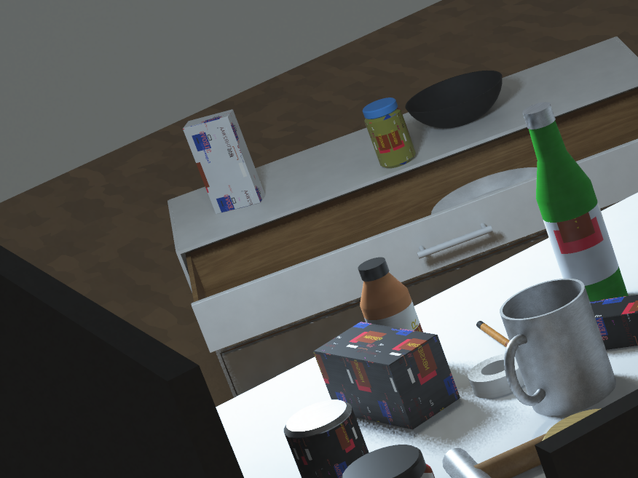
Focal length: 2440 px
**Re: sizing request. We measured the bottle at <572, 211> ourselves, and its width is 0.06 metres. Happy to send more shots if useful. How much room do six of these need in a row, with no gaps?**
0.36 metres

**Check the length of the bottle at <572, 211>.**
0.22 metres

